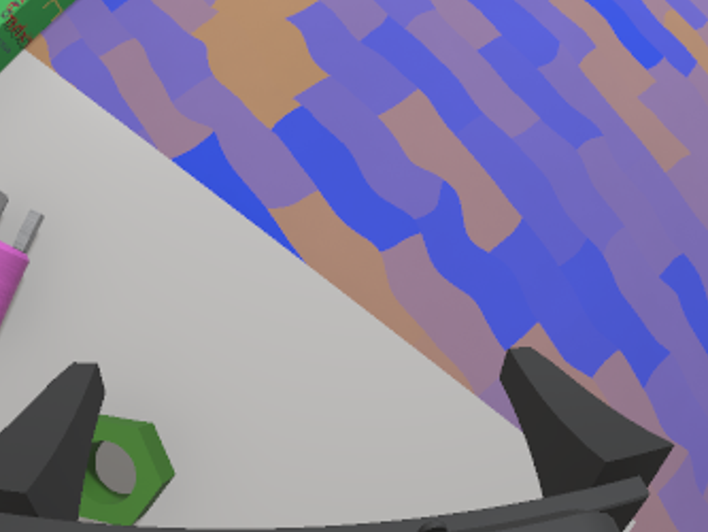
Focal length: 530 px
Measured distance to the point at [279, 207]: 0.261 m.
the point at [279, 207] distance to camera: 0.261 m
